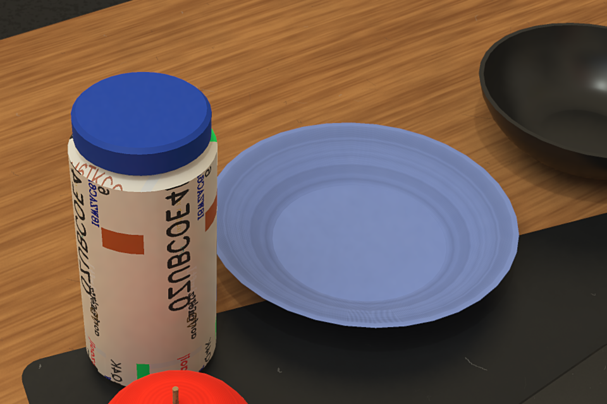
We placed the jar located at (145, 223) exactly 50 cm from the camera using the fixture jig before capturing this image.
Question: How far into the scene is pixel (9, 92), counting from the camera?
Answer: 75.8 cm

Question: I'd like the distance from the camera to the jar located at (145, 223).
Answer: 50 cm

